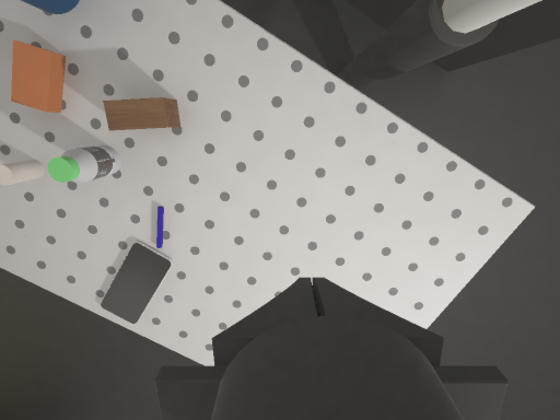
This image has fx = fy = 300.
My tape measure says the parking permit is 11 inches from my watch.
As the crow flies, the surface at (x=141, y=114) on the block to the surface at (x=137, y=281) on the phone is 10.8 inches.
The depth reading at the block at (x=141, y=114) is 14.9 inches.
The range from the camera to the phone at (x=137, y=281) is 19.5 inches.
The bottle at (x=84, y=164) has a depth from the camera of 14.7 inches.
